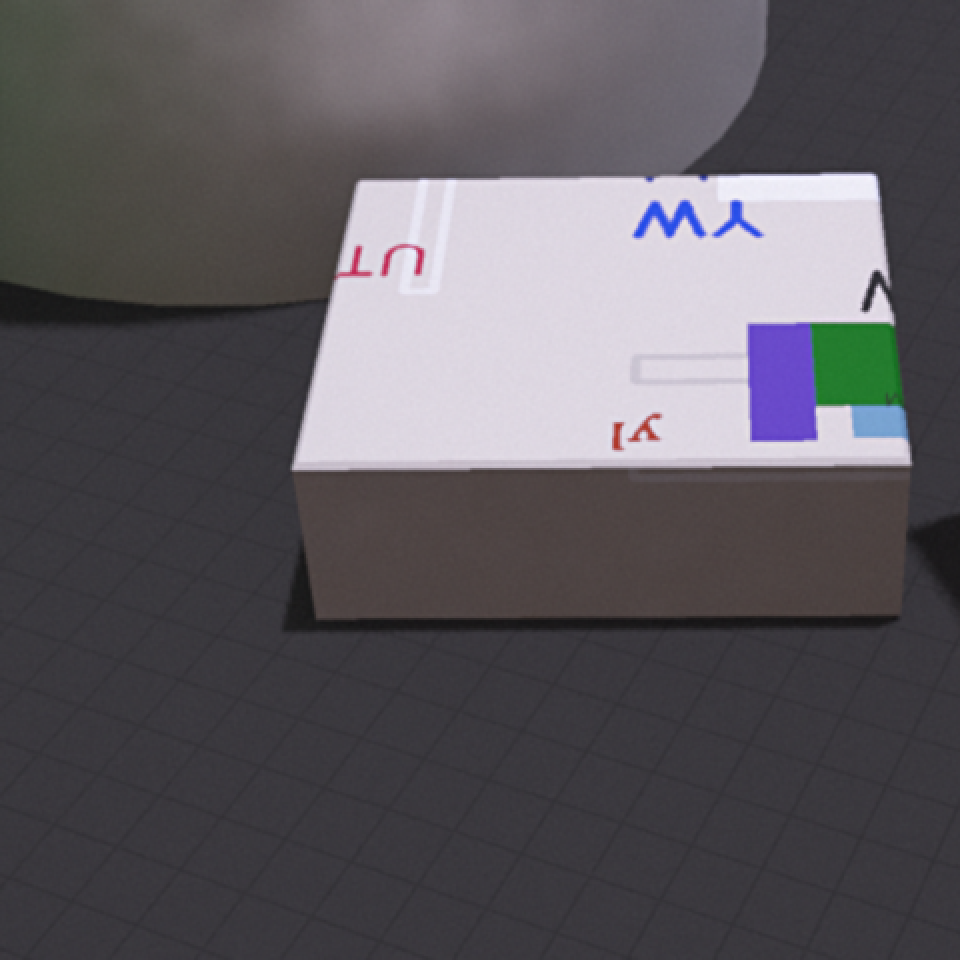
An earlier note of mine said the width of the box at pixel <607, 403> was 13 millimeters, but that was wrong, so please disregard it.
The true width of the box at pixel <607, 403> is 83 millimeters.
